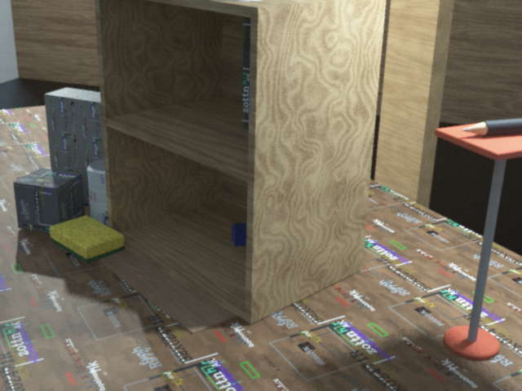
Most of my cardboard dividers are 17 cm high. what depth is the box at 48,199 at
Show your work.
Real span: about 11.3 cm
Endpoints: (15, 202), (83, 197)
Apparent span = sqrt((83 - 15)^2 + (202 - 197)^2) = 68 px
Focal length: about 700 px
Distance = focal length * real span / apparent span = 700 * 11.3 / 68 = 116.3 cm
